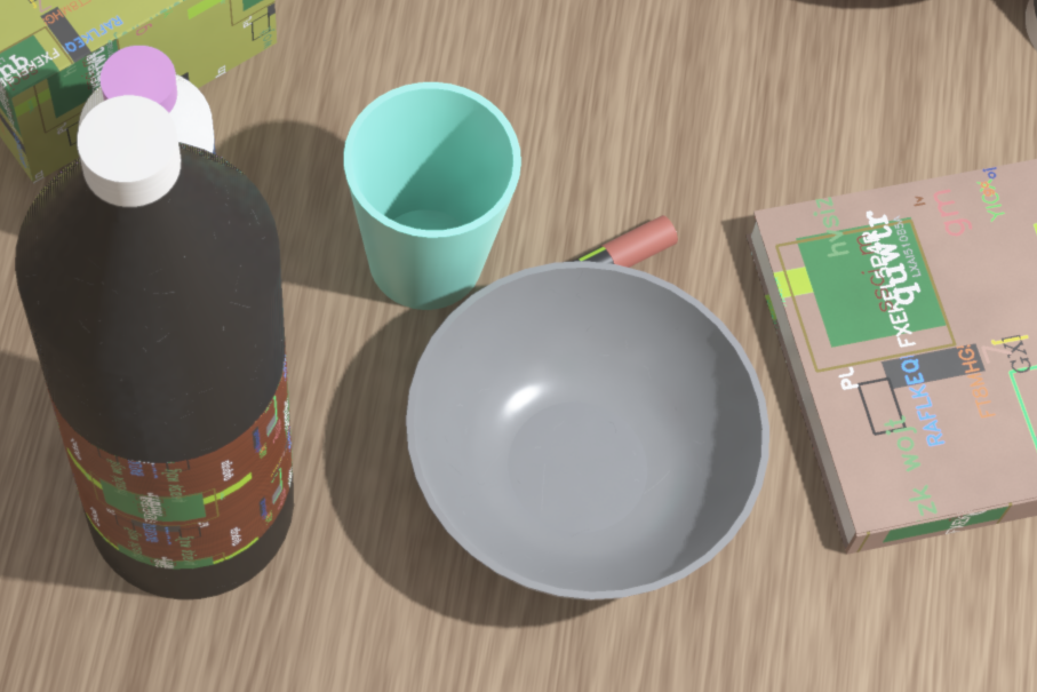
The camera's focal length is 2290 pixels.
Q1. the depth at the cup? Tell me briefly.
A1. Close to 101 cm.

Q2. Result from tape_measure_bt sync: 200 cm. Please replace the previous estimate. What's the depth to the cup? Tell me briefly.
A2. The depth is 200 cm.

